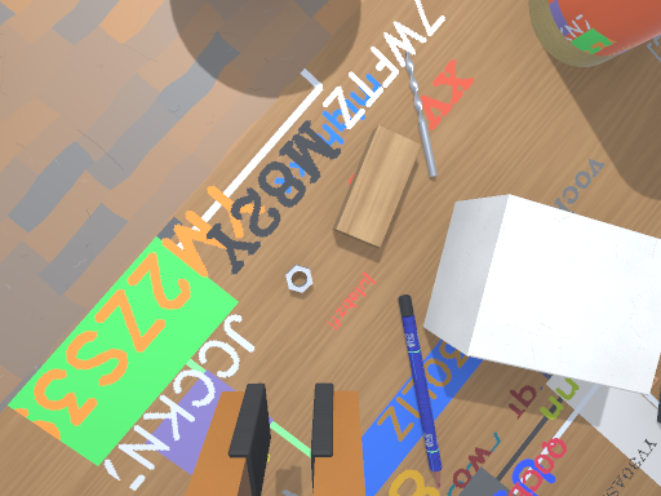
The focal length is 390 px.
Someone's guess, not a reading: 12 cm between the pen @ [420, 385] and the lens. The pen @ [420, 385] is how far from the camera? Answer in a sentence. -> The range from the camera to the pen @ [420, 385] is 21.6 cm.
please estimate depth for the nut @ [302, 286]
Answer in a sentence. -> Seen from the camera, the nut @ [302, 286] lies at a depth of 20.4 cm.
